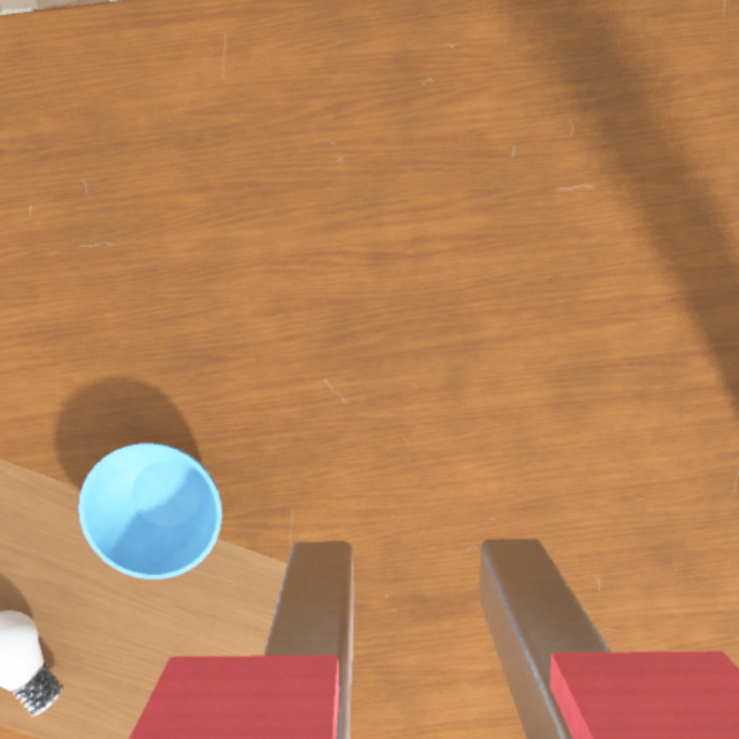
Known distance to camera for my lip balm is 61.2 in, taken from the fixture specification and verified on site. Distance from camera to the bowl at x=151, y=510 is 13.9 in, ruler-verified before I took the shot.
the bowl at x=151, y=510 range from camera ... 13.9 in
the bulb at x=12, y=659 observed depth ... 13.2 in
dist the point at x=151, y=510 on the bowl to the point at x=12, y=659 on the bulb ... 4.5 in
